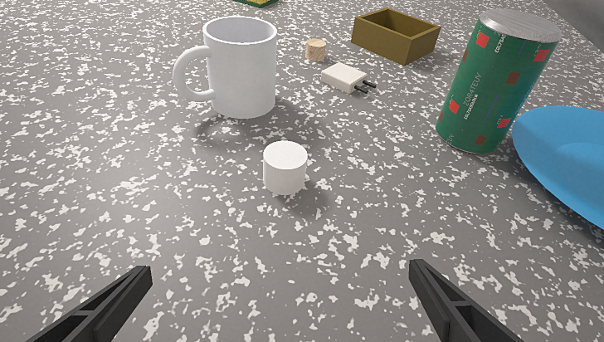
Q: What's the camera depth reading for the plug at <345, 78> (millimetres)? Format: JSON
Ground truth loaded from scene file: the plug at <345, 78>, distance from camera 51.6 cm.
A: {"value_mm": 516}
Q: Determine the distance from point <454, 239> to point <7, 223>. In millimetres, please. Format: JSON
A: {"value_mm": 402}
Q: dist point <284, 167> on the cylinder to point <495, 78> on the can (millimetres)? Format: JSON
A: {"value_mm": 243}
